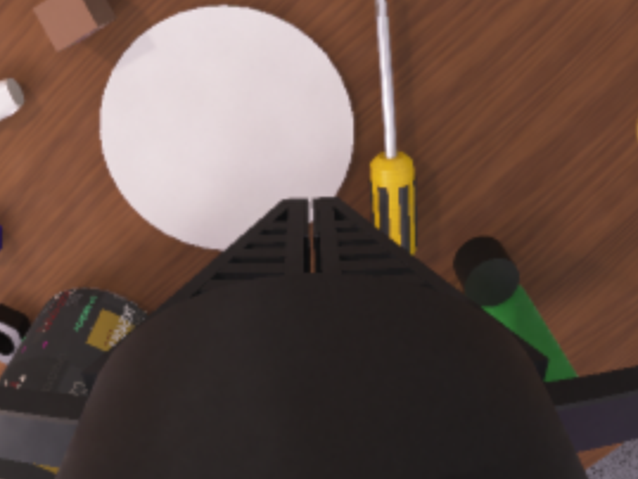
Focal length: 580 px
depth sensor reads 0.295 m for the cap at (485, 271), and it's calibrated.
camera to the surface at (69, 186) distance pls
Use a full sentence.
Along the camera's viewing axis, the surface at (69, 186) is 0.29 m out.
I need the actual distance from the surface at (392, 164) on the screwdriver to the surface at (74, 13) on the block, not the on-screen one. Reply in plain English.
Straight-line distance, the surface at (392, 164) on the screwdriver to the surface at (74, 13) on the block: 0.16 m.
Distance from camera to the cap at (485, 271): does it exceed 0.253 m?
Yes.
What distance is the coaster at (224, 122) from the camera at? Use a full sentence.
The coaster at (224, 122) has a depth from the camera of 0.272 m.
